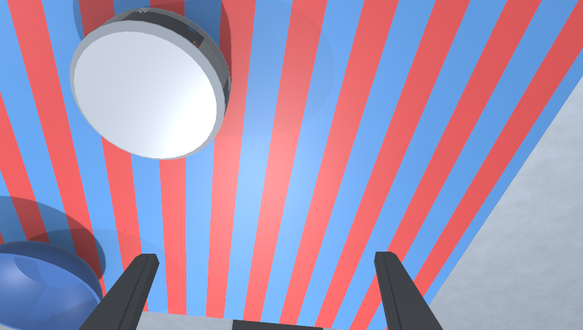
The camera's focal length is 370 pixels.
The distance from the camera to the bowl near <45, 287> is 35 centimeters.
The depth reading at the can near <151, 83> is 20 centimeters.
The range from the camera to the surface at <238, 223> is 31 centimeters.
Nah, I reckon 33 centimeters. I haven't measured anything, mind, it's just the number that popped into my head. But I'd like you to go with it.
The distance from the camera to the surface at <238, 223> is 31 centimeters.
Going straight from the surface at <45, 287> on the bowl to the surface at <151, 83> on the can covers 28 centimeters.
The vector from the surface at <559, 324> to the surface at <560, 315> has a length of 10 centimeters.
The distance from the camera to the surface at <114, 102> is 20 centimeters.
